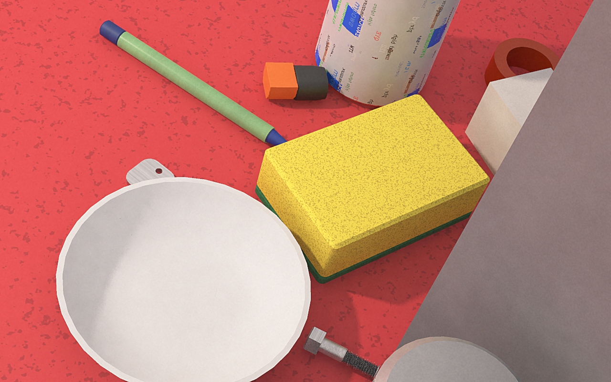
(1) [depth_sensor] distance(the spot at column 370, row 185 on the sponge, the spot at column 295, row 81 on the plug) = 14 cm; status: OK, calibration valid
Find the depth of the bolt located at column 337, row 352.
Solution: 71 cm
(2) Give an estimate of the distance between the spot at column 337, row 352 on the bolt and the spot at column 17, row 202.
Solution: 26 cm
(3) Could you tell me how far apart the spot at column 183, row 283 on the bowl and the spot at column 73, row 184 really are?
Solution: 12 cm
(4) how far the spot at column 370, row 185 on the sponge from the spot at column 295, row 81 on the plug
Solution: 14 cm
